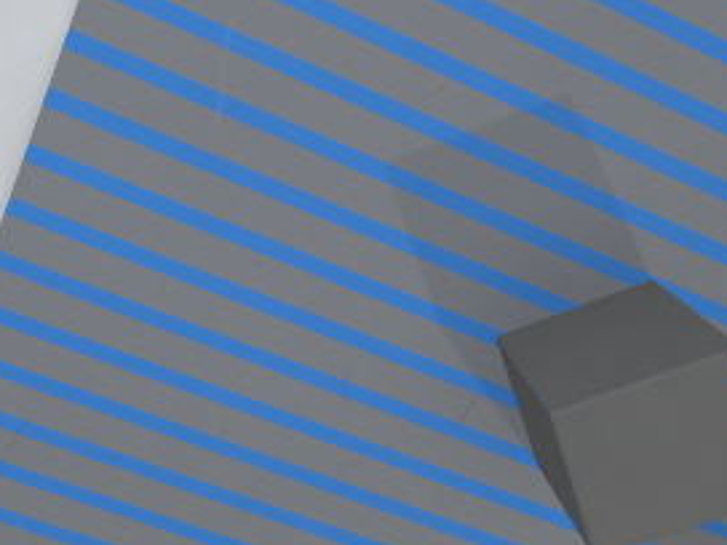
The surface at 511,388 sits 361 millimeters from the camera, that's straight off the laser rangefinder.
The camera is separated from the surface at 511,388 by 361 millimeters.
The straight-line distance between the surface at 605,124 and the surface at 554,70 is 28 millimeters.
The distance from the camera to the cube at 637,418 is 299 millimeters.
